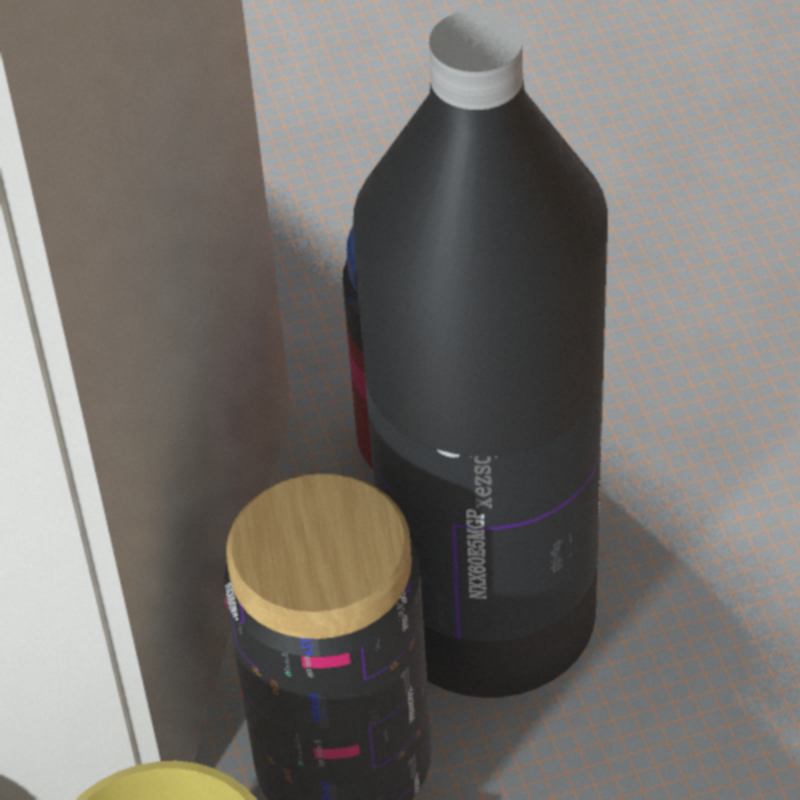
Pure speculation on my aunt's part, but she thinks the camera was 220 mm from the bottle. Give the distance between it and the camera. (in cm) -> 81.2
